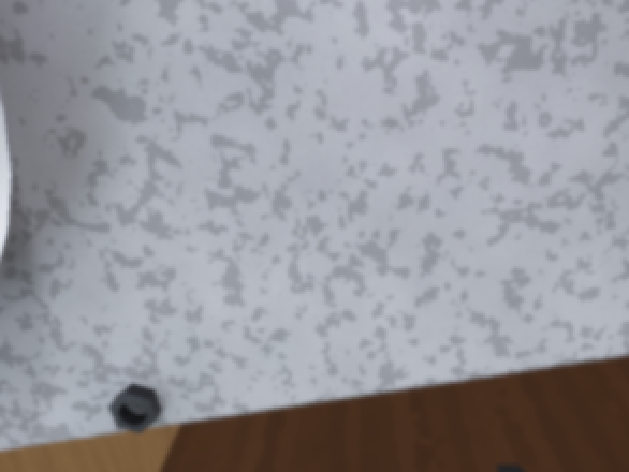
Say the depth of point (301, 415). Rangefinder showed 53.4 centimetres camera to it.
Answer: 53.4 centimetres
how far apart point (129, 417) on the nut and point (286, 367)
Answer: 3.8 centimetres
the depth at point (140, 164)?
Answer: 13.5 centimetres
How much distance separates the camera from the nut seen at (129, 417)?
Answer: 14.8 centimetres
